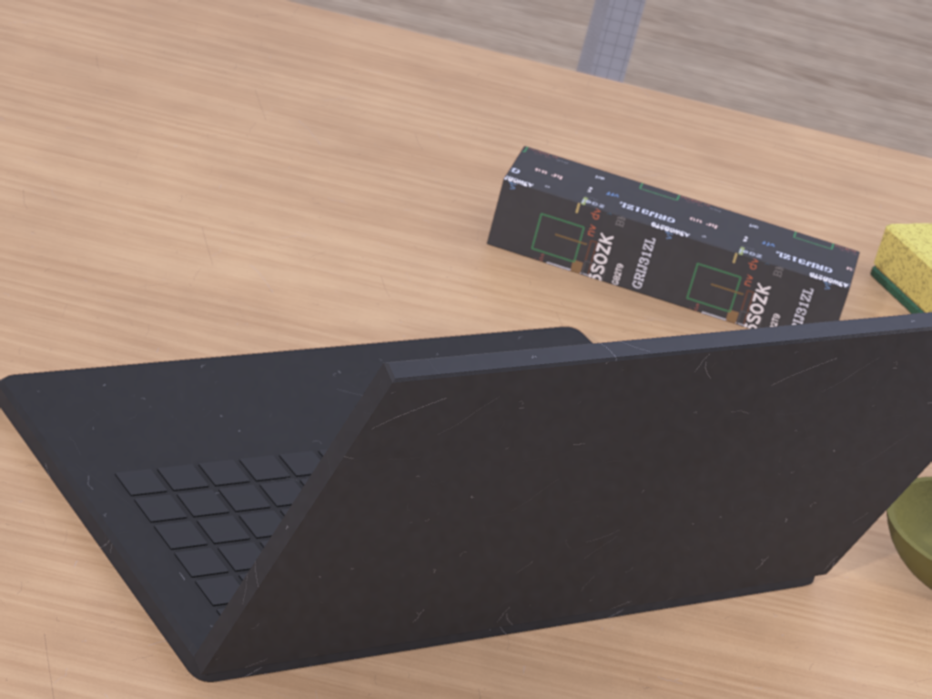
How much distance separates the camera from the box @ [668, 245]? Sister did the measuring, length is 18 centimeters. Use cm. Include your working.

Real span ≈ 18.0 cm, as given
Endpoints: (499, 193), (845, 302)
Apparent span = √((845 - 499)² + (302 - 193)²) = 363 px
Focal length ≈ 2650 px
Distance from the camera = focal length × real span / apparent span = 2650 × 18.0 / 363 = 131.4 cm
